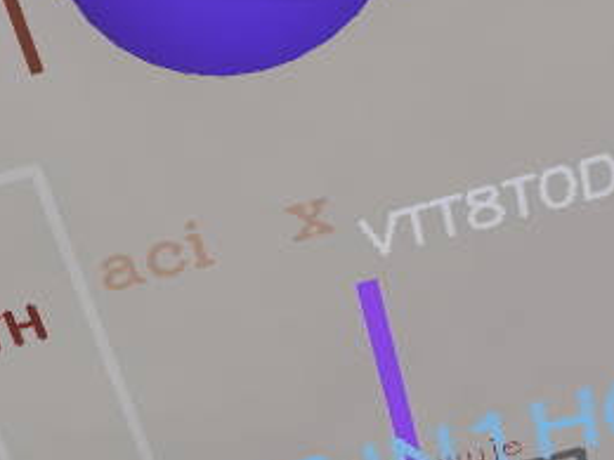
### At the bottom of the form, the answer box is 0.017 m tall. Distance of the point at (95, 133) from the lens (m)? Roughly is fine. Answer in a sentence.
Its depth is about 0.31 m.

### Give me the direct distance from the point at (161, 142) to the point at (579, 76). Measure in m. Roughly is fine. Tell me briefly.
Somewhere around 0.1 m.

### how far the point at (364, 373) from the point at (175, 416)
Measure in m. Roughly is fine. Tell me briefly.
Approximately 0.05 m.

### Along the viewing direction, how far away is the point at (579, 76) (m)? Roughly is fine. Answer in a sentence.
Its depth is about 0.32 m.

